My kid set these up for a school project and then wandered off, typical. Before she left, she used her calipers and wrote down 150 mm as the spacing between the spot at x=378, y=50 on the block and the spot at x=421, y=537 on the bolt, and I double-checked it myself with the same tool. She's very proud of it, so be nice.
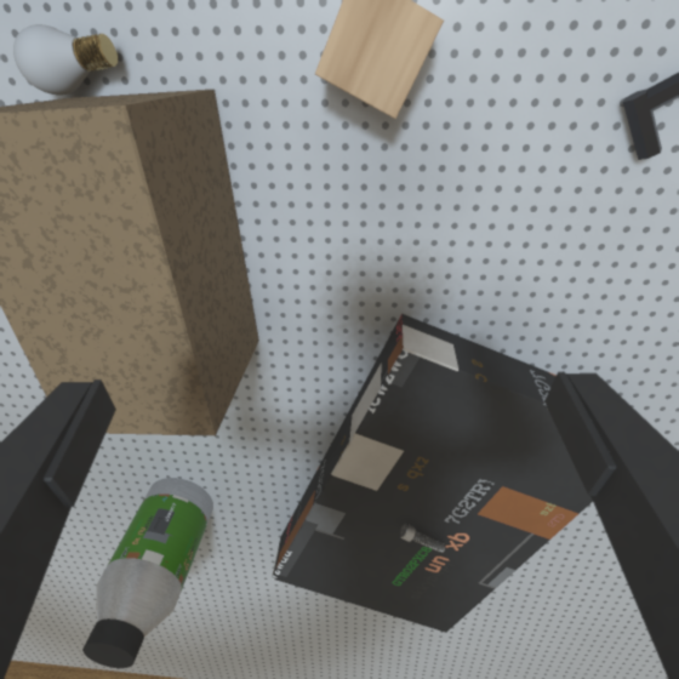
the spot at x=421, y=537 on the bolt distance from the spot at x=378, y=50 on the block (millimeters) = 150
